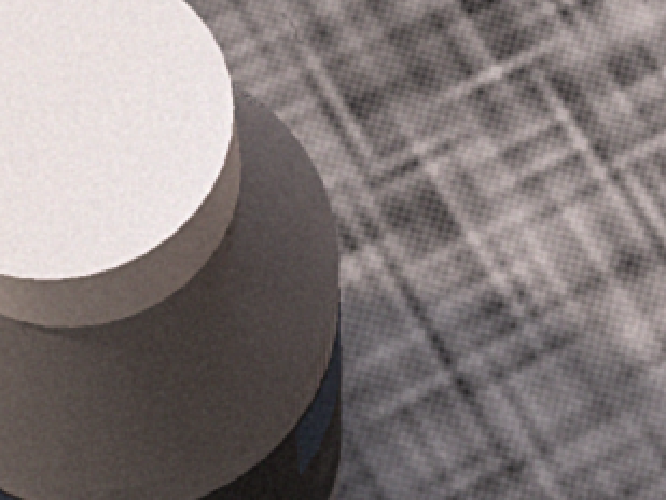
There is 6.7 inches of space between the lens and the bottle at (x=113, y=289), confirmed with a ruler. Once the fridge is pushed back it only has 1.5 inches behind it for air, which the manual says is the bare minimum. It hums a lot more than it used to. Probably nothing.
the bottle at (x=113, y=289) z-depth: 6.7 inches
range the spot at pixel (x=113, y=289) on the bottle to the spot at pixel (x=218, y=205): 0.5 inches
